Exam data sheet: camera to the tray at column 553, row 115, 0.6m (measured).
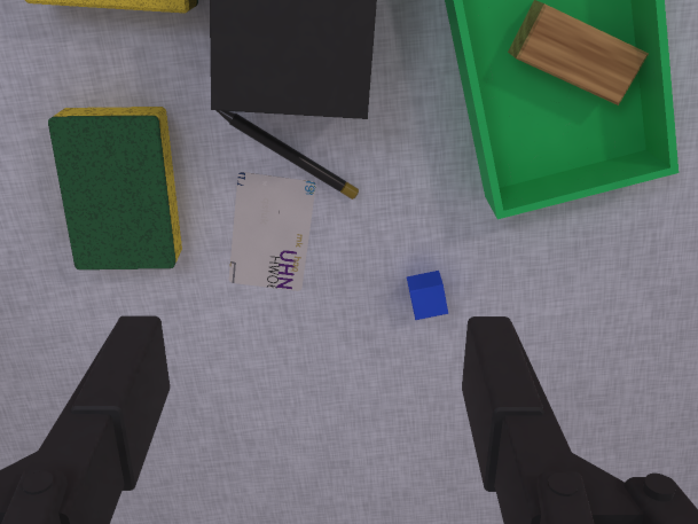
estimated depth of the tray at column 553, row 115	0.6m
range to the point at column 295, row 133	0.61m
